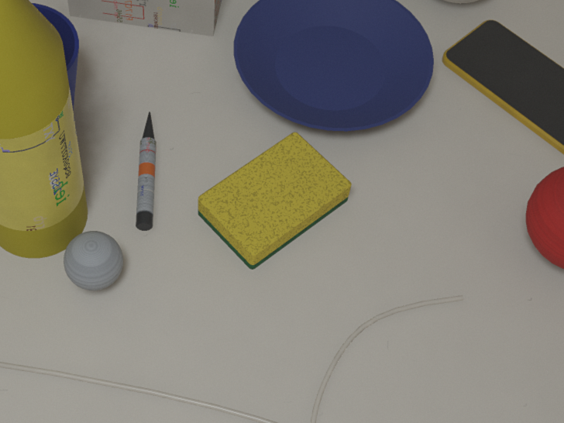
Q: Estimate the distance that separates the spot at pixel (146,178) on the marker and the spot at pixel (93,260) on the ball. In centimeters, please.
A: approx. 9.8 cm
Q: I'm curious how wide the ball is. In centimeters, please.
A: approx. 4.1 cm
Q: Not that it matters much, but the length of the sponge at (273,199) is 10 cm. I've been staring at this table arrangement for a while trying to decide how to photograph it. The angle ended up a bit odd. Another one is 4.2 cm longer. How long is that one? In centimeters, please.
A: 14.2 cm
